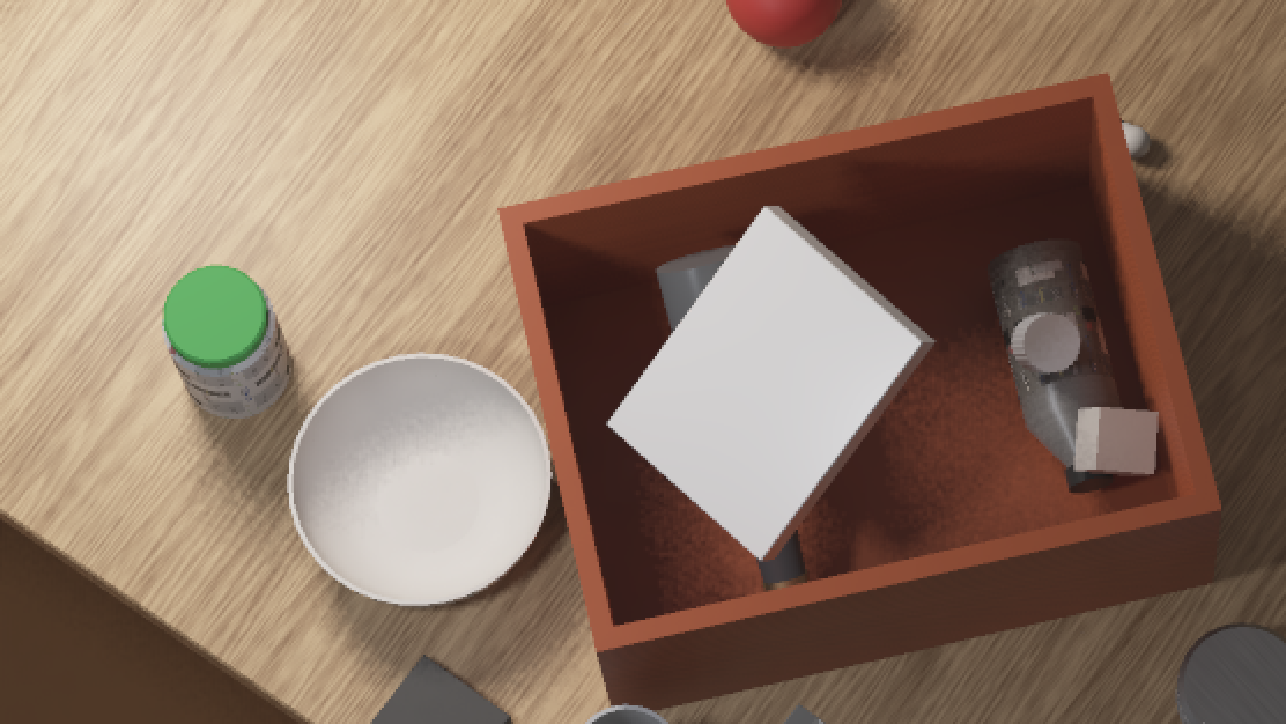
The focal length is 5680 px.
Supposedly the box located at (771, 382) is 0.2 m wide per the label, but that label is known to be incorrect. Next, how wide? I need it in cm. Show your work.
Depth ≈ 356.4 cm
Endpoints: (683, 319), (856, 448)
Size in pixels = sqrt((856 - 683)^2 + (448 - 319)^2) = 216 px
True size = depth * size in pixels / focal length = 356.4 * 216 / 5680 = 13.6 cm
